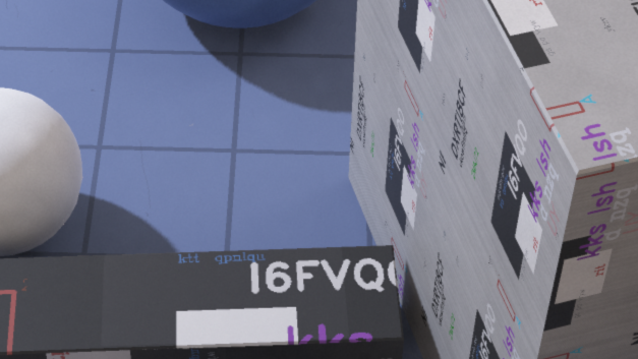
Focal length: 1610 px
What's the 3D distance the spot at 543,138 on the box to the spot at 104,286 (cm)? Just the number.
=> 21.8
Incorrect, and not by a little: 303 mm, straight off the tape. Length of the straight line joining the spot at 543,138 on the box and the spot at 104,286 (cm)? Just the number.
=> 30.3
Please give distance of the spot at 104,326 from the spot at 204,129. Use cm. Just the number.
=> 19
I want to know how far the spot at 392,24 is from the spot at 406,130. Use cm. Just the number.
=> 5.4
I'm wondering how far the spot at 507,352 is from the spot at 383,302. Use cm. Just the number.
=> 12.3
